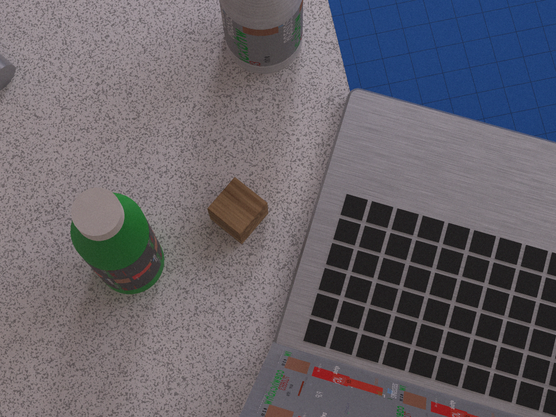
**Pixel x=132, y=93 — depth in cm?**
80.4 cm

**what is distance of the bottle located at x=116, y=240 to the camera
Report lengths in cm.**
65.2 cm

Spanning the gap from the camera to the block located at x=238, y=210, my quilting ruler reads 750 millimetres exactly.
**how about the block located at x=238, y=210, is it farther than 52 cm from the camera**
Yes

